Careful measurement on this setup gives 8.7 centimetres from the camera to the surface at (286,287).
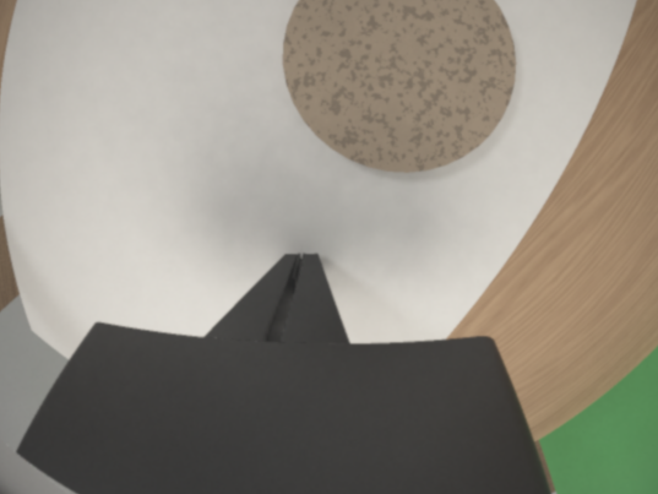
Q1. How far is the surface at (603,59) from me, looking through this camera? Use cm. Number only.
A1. 6.3

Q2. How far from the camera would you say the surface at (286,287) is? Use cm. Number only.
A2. 8.7

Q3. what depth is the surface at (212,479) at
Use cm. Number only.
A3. 3.3

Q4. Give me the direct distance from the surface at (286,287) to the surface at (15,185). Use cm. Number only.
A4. 17.1

